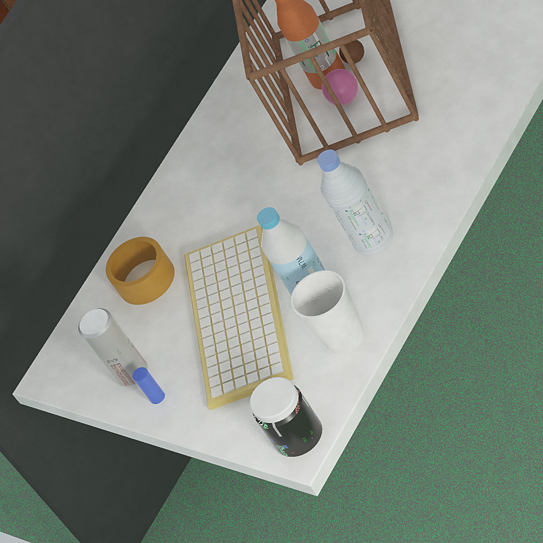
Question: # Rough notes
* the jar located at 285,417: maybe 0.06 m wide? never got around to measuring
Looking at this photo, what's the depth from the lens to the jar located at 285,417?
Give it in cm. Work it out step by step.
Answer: Physical size ≈ 7.2 cm
Edge pixels: (263, 431), (307, 402)
Size in the image = √((307 - 263)² + (431 - 402)²) = 53 px
Focal length ≈ 2270 px
Depth = focal length × physical size / size in the image = 2270 × 7.2 / 53 = 308.4 cm
